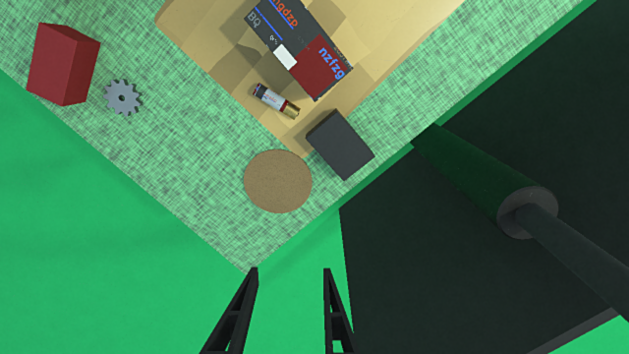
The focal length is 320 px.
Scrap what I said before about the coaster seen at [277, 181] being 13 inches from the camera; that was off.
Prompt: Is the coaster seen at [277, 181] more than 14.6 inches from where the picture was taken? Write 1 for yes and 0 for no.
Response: 1

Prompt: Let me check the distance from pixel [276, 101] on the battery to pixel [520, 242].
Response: approx. 20 inches

